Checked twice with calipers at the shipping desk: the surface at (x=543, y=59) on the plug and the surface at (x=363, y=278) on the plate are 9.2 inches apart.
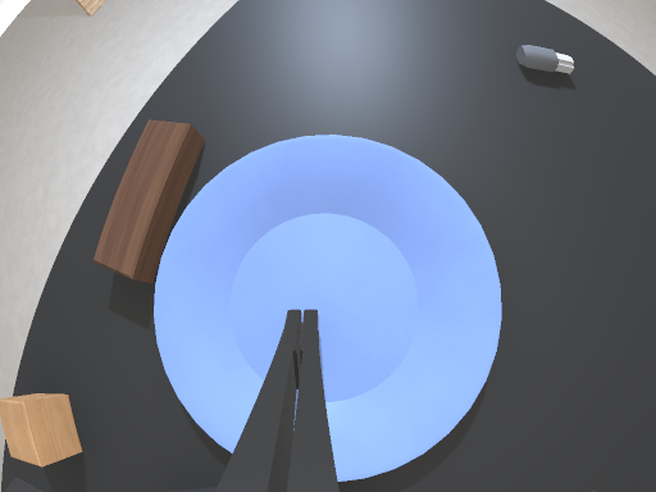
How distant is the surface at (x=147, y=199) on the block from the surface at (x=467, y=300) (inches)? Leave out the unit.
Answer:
8
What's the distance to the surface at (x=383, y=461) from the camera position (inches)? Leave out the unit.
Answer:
5.9
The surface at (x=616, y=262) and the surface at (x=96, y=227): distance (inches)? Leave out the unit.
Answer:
16
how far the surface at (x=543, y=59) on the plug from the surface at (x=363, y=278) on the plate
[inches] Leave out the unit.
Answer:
9.2
